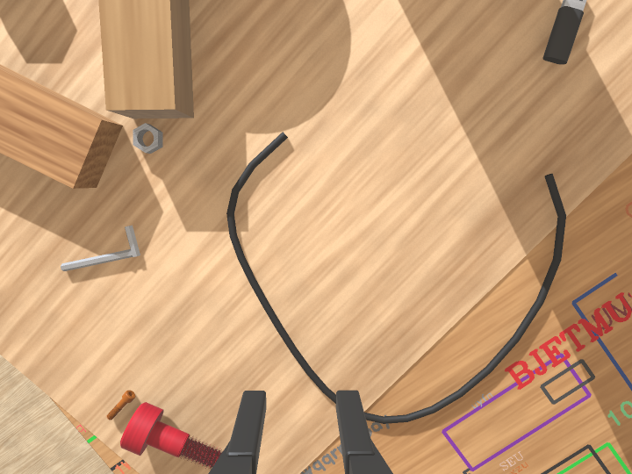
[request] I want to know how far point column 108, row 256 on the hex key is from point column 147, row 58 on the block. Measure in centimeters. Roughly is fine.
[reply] 13
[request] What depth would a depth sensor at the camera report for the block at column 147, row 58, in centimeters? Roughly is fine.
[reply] 24
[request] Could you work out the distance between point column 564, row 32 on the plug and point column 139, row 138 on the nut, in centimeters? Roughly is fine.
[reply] 27
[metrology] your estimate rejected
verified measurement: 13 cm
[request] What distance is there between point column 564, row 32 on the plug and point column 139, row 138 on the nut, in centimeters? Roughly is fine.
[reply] 13
